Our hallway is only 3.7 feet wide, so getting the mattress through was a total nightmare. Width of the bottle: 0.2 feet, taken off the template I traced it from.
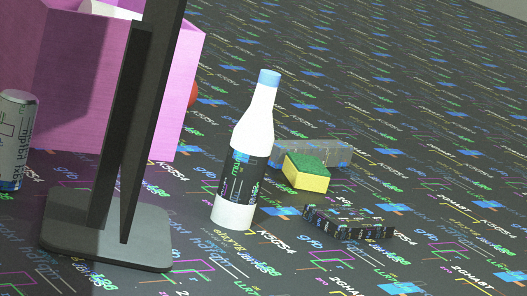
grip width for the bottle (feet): 0.2
